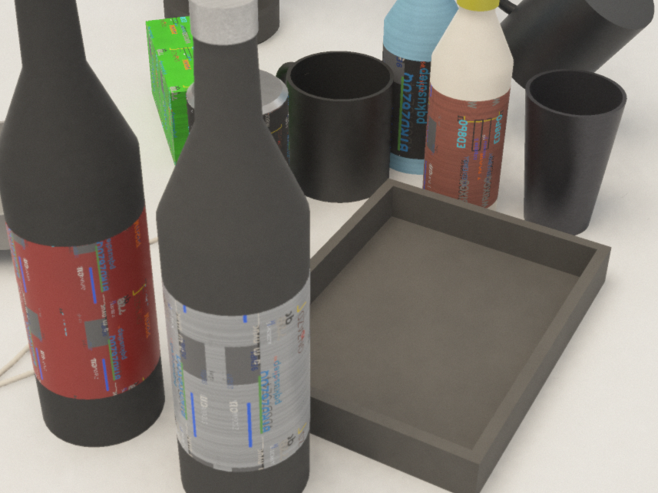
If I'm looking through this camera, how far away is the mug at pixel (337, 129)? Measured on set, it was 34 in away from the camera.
34 in.
